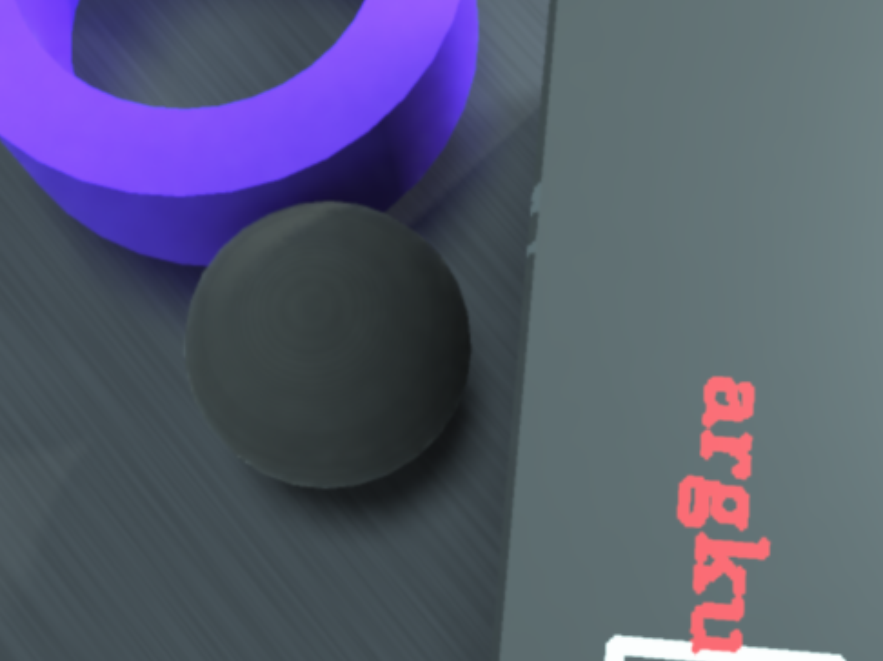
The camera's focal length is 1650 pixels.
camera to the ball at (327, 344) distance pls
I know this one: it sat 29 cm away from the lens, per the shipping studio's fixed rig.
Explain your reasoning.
Distance: about 29.0 cm (given)
So the depth is 29.0 cm.
